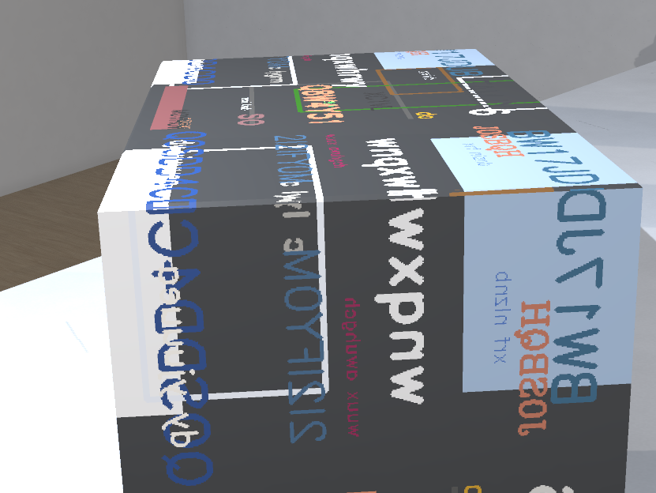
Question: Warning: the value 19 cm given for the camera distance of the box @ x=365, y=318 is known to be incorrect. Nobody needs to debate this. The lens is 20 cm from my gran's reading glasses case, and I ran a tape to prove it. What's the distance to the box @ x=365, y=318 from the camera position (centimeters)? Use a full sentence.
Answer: Measured from the camera, the box @ x=365, y=318 is 20.4 cm away.

